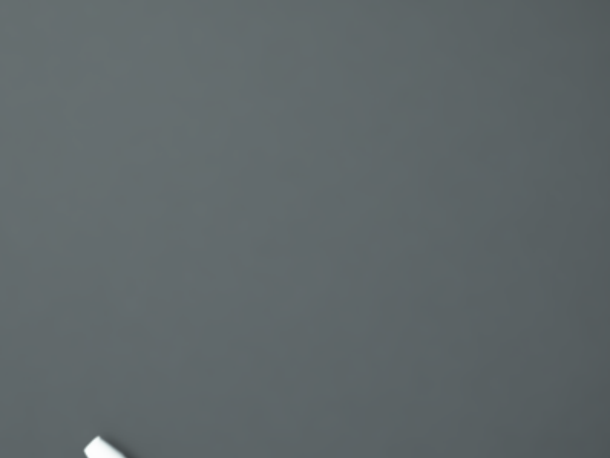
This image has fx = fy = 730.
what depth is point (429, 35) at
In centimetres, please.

19 cm

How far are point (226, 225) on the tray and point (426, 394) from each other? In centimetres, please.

7 cm

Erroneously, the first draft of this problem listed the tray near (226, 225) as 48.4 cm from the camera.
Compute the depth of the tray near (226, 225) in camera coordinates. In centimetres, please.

18.9 cm

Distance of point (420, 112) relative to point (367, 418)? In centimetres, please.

8.2 cm

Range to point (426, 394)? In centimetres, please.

19.9 cm

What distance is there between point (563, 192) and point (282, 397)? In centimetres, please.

9 cm

